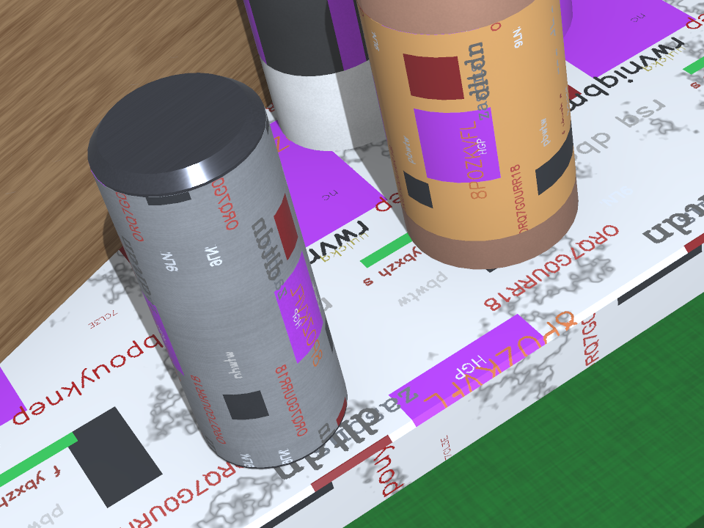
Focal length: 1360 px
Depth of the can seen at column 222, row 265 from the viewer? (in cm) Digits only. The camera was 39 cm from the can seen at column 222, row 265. 39
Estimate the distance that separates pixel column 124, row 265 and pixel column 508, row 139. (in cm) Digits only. 17.2
